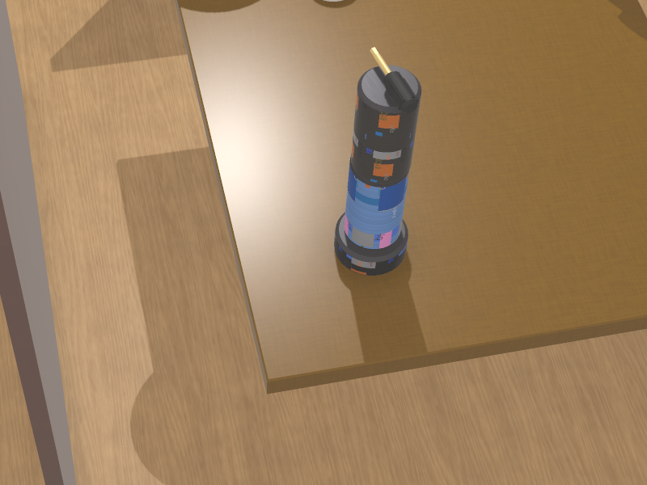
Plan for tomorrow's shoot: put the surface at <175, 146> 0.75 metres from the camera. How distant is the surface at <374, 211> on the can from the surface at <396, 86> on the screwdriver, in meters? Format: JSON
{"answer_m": 0.19}

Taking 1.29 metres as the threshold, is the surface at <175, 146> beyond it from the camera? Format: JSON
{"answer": true}

